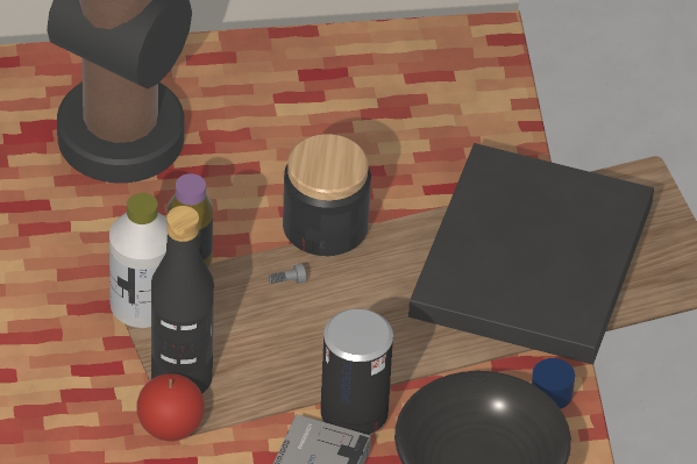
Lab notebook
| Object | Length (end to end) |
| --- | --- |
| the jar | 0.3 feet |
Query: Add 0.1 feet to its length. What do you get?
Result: 0.4 feet
